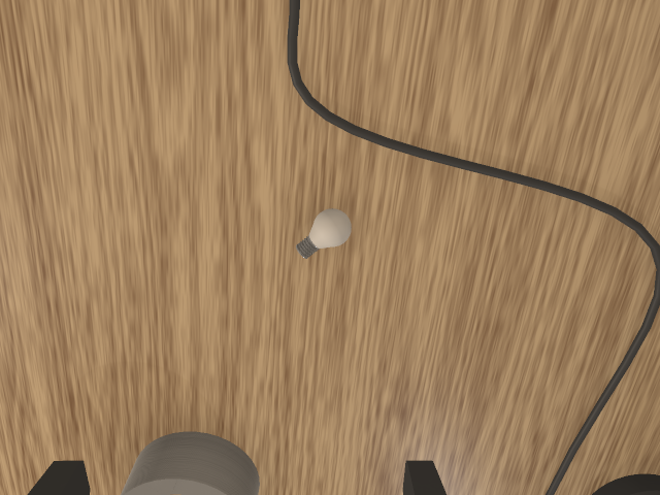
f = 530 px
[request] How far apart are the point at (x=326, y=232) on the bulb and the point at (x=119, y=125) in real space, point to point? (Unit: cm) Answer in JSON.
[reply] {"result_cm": 14.6}
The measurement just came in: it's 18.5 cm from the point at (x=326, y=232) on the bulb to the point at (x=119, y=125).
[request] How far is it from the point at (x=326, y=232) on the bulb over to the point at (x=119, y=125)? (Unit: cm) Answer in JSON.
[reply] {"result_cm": 18.5}
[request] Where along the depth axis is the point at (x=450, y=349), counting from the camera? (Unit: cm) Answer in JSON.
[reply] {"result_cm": 50.4}
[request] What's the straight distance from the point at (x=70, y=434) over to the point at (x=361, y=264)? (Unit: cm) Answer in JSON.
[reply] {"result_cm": 35.7}
